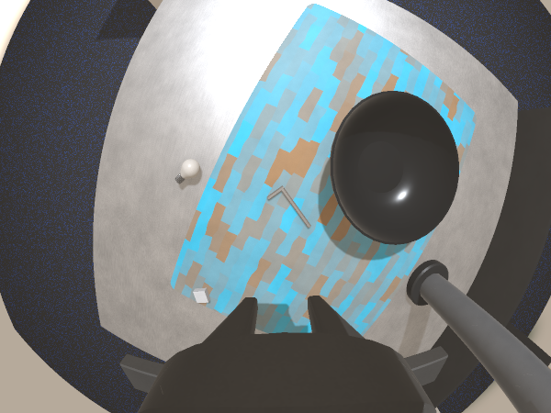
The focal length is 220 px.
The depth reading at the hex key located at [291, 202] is 308 millimetres.
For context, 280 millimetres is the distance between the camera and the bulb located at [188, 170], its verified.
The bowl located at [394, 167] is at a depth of 293 millimetres.
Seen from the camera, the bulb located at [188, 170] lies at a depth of 280 millimetres.
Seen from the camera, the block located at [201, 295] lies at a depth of 331 millimetres.
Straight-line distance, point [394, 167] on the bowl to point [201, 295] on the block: 362 millimetres.
